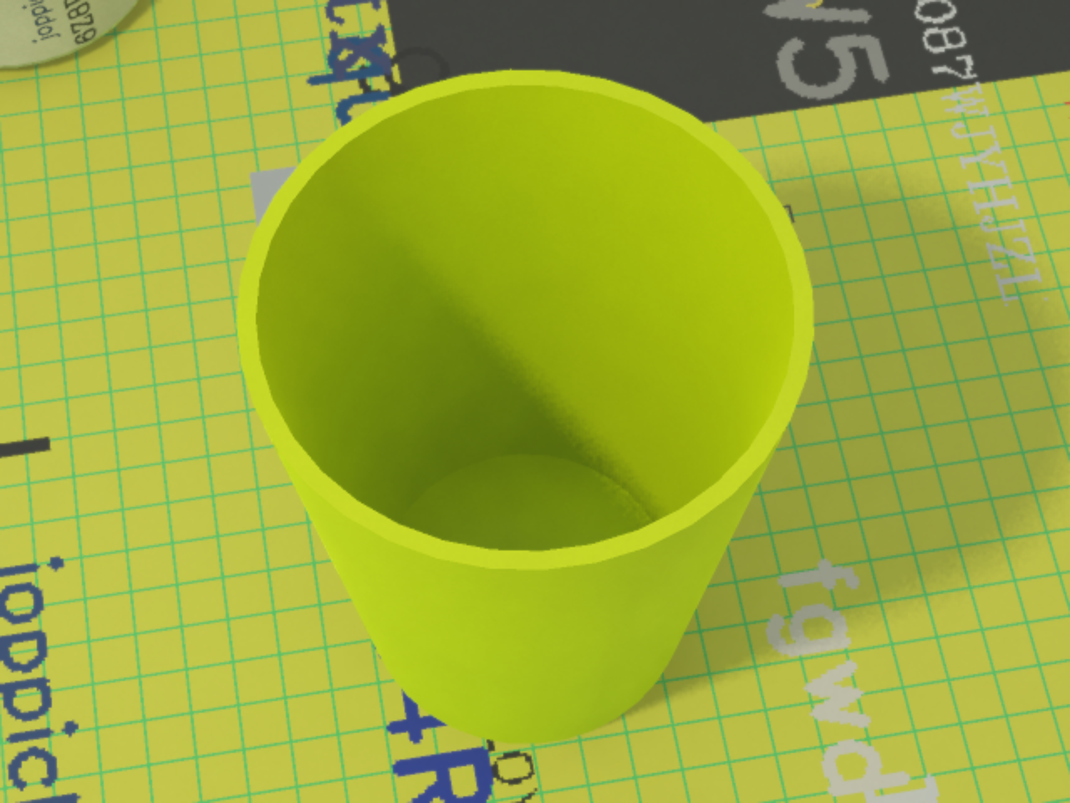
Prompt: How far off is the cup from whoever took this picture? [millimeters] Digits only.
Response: 456

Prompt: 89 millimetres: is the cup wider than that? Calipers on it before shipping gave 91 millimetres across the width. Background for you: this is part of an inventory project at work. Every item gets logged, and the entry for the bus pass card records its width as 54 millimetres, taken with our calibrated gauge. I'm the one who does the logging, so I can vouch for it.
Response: yes

